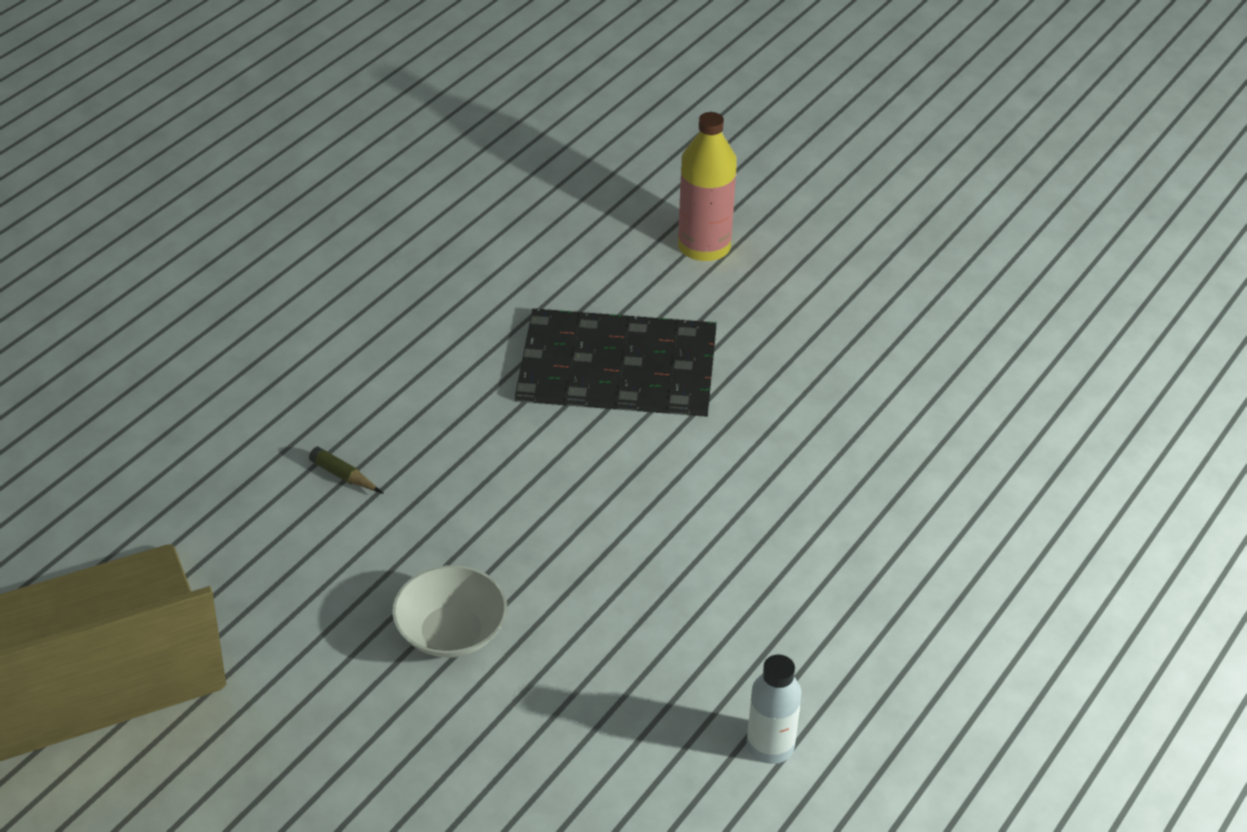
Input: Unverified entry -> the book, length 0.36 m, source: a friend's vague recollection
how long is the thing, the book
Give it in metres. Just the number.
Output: 0.22
